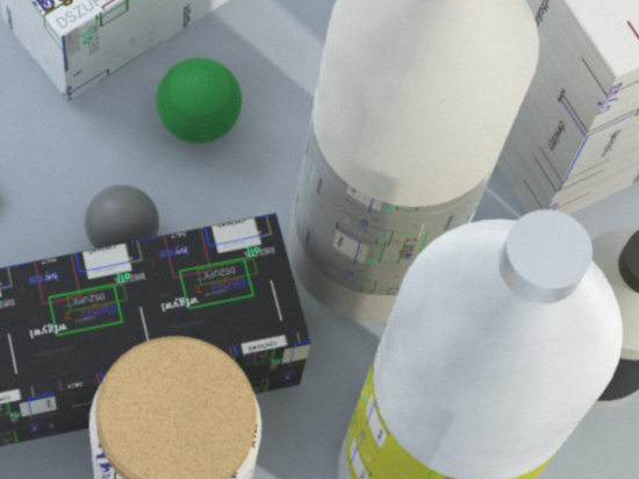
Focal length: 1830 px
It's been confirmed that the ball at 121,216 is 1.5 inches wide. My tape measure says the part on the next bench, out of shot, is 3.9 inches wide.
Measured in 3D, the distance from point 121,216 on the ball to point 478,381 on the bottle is 11.8 inches.
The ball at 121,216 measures 1.5 inches across.
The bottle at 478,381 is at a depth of 27.4 inches.
